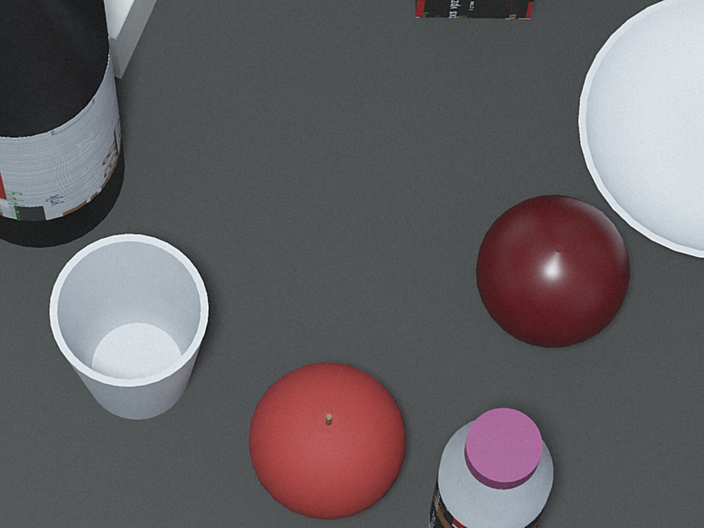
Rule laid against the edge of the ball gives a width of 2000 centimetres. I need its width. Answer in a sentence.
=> That 2000 centimetres doesn't fit this picture. I'd estimate 7 centimetres.
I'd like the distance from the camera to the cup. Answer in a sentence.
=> The camera is 146 centimetres from the cup.
